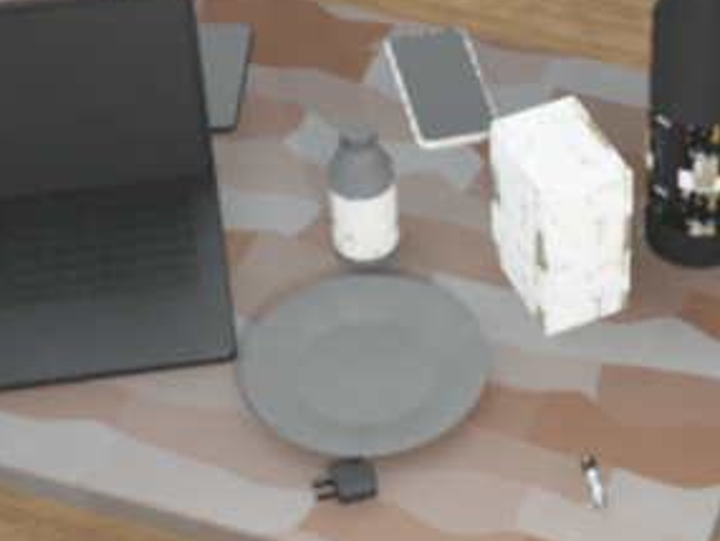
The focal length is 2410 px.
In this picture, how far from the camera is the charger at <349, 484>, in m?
roughly 1.81m
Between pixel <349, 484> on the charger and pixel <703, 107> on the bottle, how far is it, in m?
roughly 0.4m
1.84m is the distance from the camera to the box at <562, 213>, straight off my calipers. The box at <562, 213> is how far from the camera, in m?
1.84m
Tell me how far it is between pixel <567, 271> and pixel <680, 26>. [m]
roughly 0.22m
